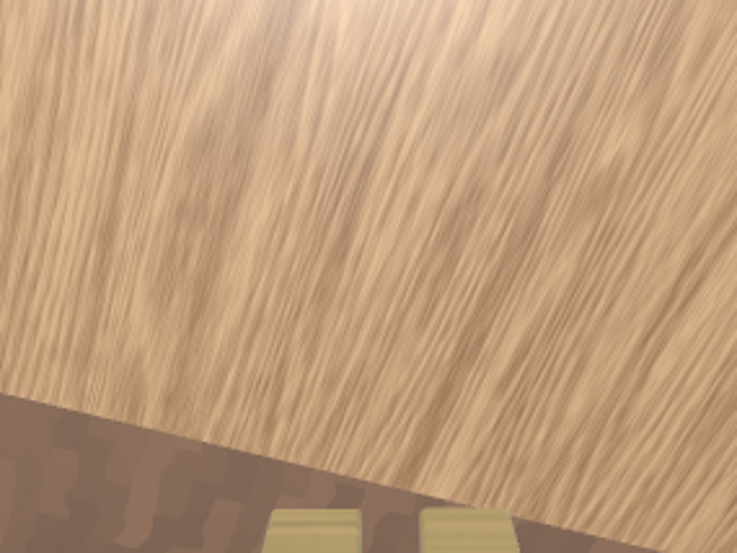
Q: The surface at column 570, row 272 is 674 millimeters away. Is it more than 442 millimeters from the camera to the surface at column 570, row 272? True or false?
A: True.
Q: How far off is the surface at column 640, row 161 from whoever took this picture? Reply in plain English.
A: The camera is 634 millimeters from the surface at column 640, row 161.
